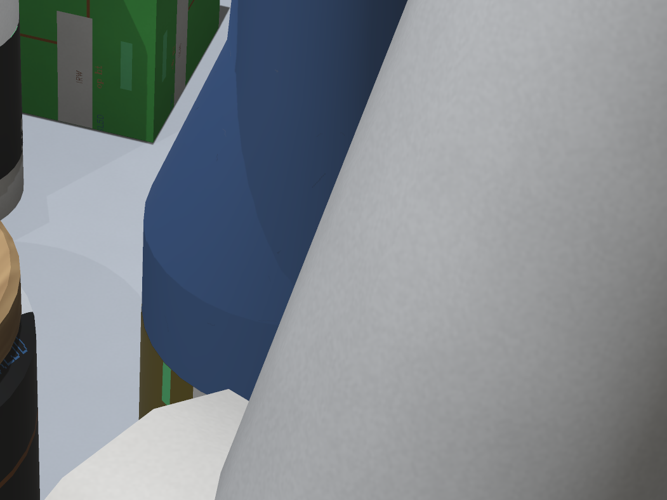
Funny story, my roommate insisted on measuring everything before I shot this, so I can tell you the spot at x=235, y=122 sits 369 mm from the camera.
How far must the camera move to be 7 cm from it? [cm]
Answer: 29.9 cm
